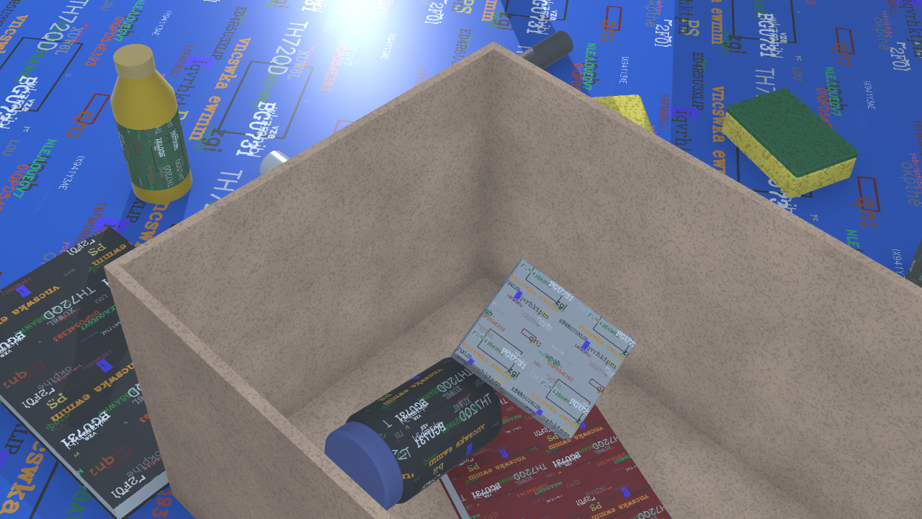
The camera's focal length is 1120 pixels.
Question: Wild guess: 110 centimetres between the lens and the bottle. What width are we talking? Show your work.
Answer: Depth ~ 90.5 cm
Opposite edges: (118, 131), (179, 115)
Apparent size = sqrt((179 - 118)**2 + (131 - 115)**2) = 63 px
Real size = depth * apparent size / focal length = 90.5 * 63 / 1120 = 5.1 cm
